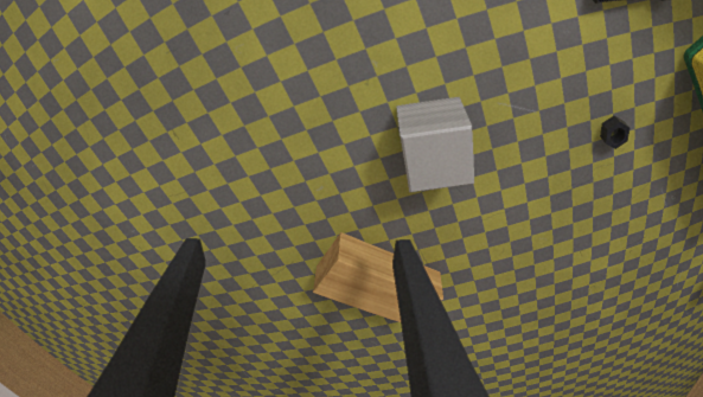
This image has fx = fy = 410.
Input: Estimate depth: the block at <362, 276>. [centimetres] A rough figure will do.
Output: 21 cm
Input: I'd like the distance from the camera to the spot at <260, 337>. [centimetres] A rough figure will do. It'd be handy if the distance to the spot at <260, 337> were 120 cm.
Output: 29 cm
